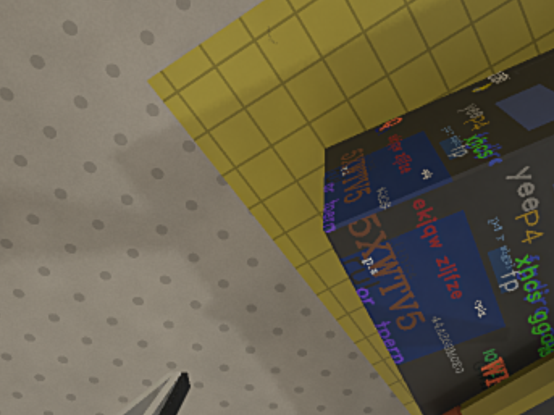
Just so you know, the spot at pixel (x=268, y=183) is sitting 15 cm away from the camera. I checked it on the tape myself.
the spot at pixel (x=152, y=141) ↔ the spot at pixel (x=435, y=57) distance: 8 cm
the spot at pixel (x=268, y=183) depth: 15 cm
